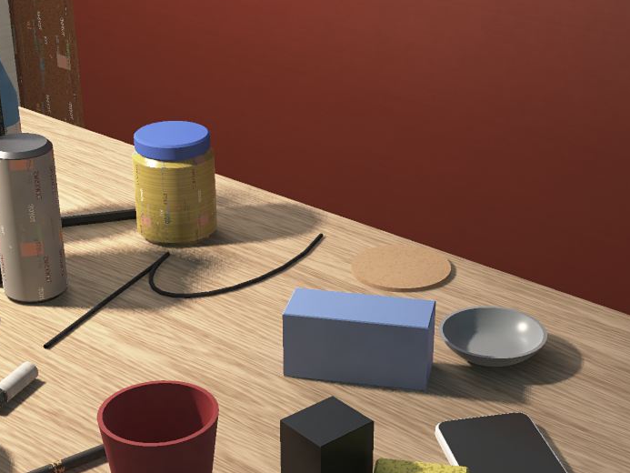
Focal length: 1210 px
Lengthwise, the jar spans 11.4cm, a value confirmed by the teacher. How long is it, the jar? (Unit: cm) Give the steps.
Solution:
Physical size ≈ 11.4 cm (as stated)
No estimate is needed, so the answer is 11.4 cm.
